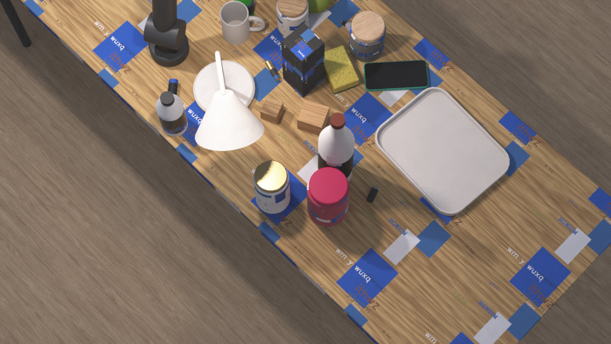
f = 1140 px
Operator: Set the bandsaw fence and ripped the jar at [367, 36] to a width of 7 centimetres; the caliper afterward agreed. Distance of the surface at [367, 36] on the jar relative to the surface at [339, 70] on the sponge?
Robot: 9 centimetres
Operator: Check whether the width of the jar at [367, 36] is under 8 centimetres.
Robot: Yes
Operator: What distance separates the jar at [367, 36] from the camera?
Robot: That's 224 centimetres.
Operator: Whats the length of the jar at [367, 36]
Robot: 11 centimetres end to end.
